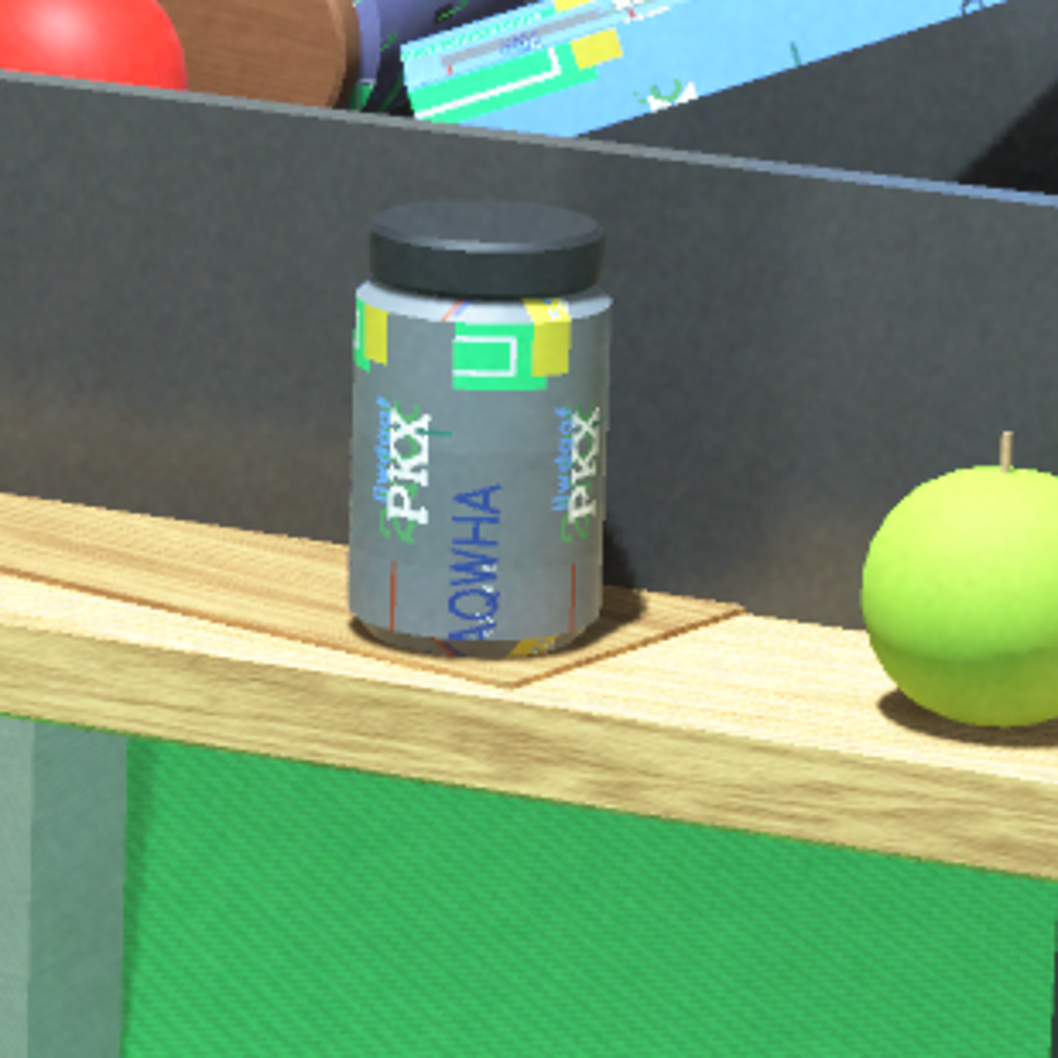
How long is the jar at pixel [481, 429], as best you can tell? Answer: 12 cm
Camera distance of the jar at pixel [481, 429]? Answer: 163 cm
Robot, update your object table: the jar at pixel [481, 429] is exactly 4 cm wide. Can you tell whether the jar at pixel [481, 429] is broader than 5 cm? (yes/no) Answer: No
